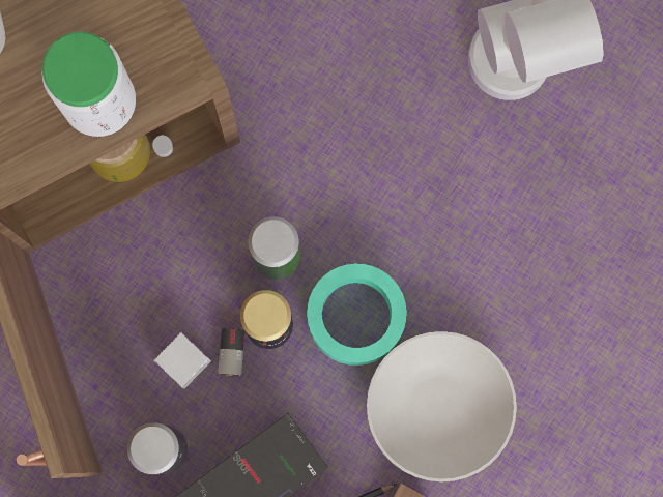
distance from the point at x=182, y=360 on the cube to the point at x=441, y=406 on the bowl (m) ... 0.29
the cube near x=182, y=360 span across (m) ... 0.05
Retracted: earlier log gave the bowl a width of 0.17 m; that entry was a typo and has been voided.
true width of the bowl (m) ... 0.16
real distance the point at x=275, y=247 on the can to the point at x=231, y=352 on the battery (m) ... 0.16
